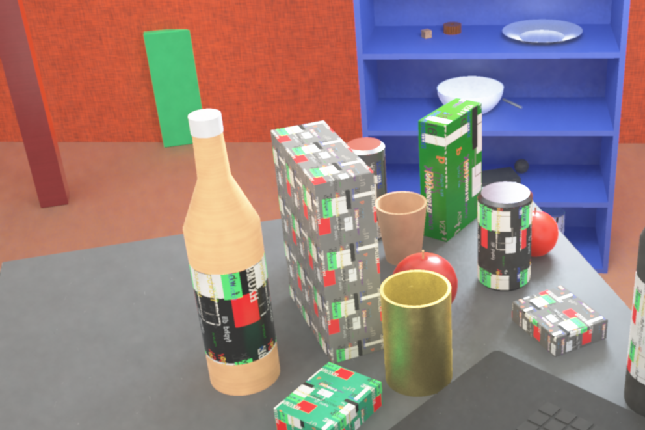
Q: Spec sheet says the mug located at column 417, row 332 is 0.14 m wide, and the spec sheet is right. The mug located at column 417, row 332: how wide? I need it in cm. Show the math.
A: Real span = 14.0 cm (from the question)
So the width is 14.0 cm.
